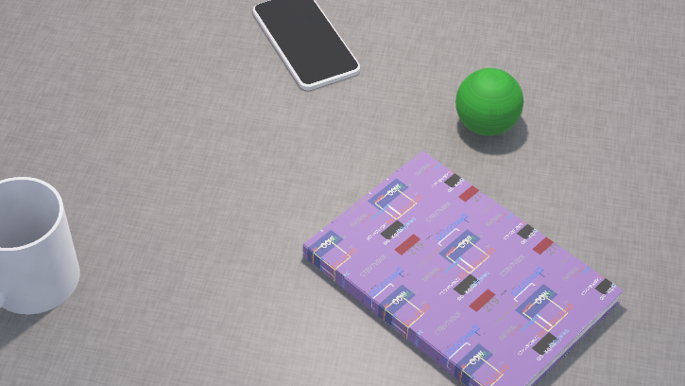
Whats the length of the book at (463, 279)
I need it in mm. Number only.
240
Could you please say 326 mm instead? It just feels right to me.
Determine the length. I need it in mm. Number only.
240
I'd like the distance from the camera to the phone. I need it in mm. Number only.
1295
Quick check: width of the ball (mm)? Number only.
65
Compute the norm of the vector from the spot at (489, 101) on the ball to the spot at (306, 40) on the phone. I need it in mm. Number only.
232
